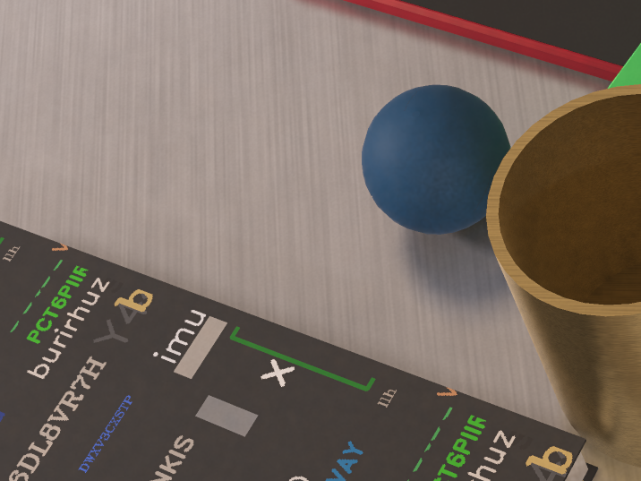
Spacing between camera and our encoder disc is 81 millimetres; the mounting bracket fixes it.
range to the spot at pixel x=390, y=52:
584 millimetres
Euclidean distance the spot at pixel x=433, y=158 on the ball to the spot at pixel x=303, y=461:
90 millimetres
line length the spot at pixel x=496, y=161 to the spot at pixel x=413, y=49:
82 millimetres
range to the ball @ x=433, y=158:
504 millimetres
